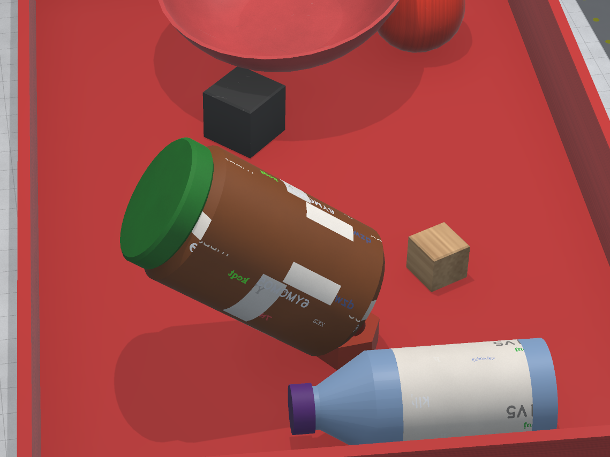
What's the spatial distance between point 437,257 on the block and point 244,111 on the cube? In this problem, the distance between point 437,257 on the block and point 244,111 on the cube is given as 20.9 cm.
20.9 cm.
